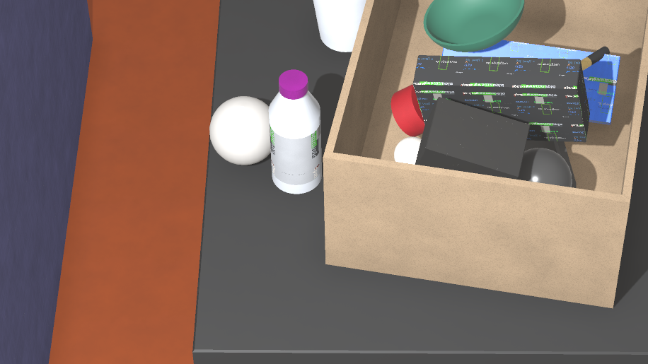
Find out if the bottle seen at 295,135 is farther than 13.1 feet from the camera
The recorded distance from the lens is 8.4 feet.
nope

